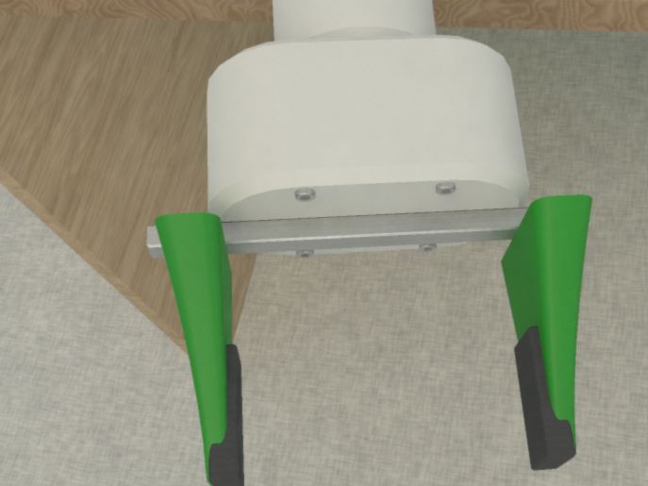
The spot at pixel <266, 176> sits 23 cm from the camera.
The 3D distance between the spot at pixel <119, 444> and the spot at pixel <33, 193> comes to 53 cm.
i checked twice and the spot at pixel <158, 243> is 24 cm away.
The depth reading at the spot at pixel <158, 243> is 24 cm.
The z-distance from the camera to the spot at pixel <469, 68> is 24 cm.
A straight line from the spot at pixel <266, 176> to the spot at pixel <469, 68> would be 6 cm long.
